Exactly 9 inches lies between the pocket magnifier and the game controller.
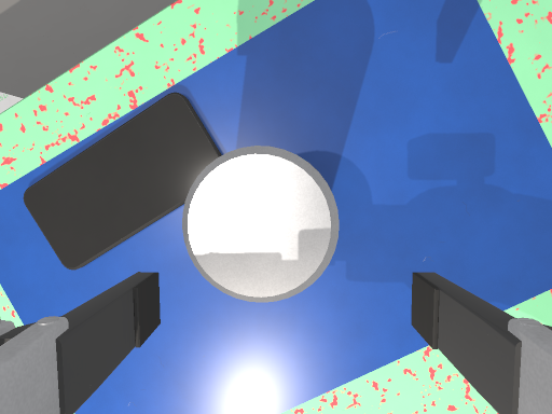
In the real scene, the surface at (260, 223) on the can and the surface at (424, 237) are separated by 6.2 inches, point to point.
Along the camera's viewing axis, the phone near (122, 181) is 10.5 inches out.
